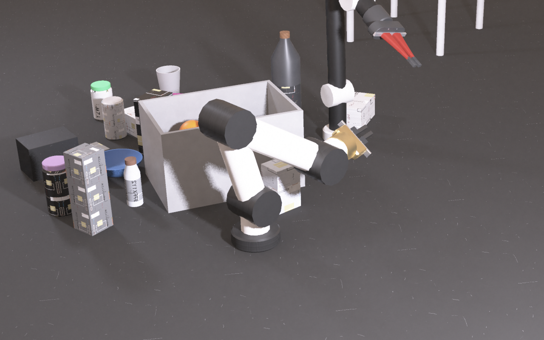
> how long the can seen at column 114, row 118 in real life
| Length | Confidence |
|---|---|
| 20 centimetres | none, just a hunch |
13 centimetres
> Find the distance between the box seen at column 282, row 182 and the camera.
237 centimetres
